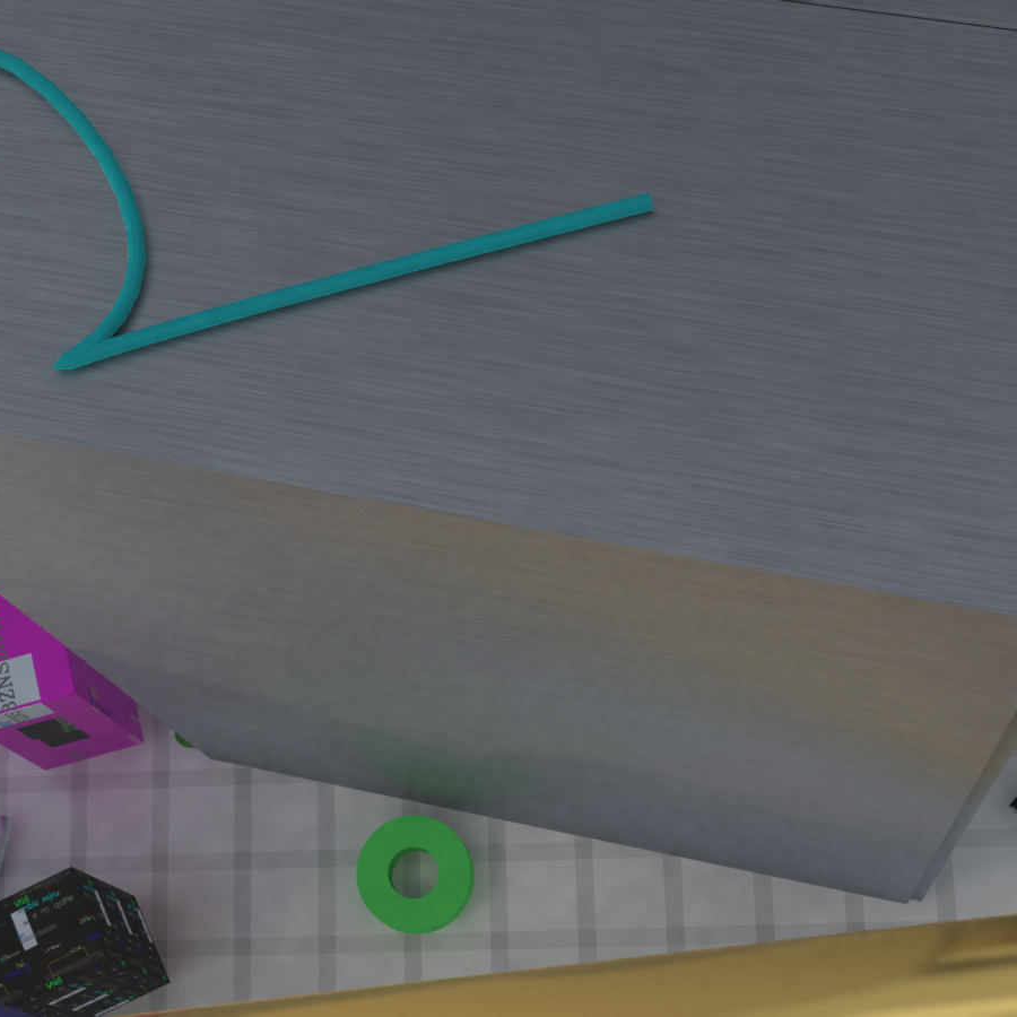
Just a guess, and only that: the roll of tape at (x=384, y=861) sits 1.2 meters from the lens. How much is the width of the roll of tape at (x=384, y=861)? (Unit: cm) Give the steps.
Distance ≈ 146.9 cm
Edges: (373, 833), (457, 917)
Apparent span = sqrt((457 - 373)^2 + (917 - 833)^2) = 119 px
Focal length ≈ 2360 px
Actual span = distance * apparent span / focal length = 146.9 * 119 / 2360 = 7.4 cm
